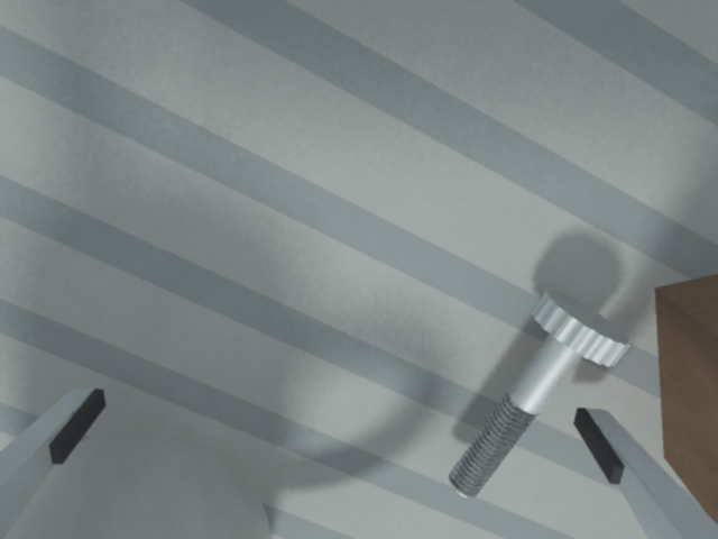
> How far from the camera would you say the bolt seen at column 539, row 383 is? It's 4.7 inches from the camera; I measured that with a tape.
4.7 inches
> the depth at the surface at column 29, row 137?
around 4.5 inches
